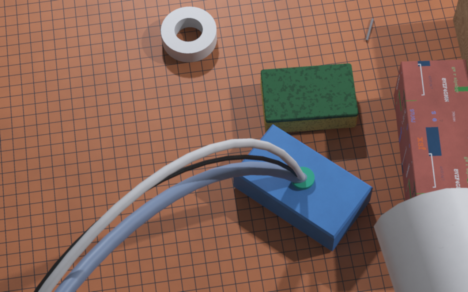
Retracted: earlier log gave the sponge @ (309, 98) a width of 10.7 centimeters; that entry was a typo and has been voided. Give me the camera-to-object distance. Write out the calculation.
Actual size: about 7.0 cm
Edge pixels: (307, 66), (311, 130)
Size in pixels = sqrt((311 - 307)^2 + (130 - 66)^2) = 64 px
Focal length: about 1130 px
Distance from the camera = focal length * actual size / size in pixels = 1130 * 7.0 / 64 = 123.6 cm
